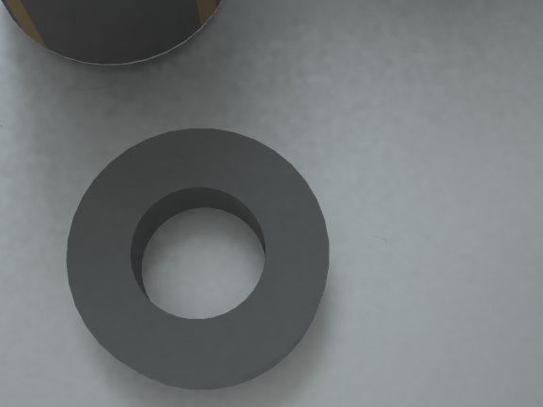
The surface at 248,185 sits 21.4 centimeters from the camera.
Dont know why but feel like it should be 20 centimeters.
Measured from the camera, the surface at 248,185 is 21.4 centimeters away.
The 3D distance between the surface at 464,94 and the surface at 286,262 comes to 7.3 centimeters.
